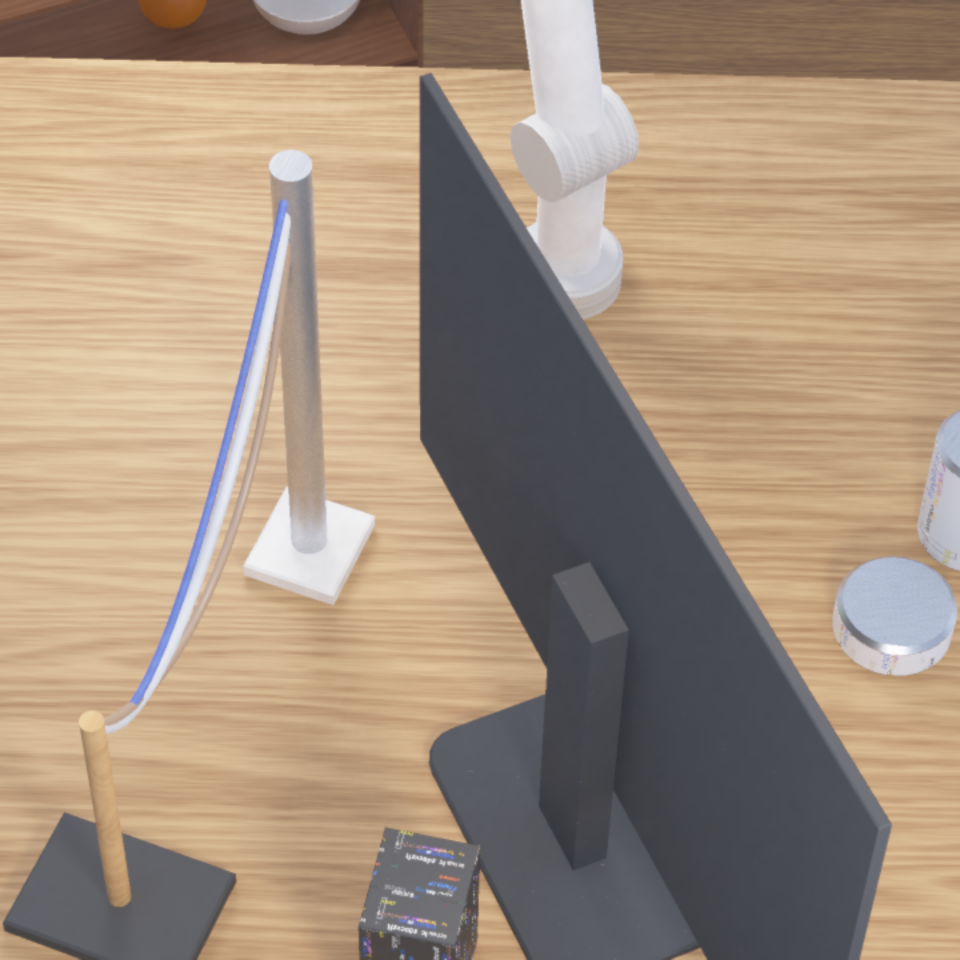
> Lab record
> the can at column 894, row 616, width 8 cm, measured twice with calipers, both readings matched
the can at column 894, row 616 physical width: 8 cm.
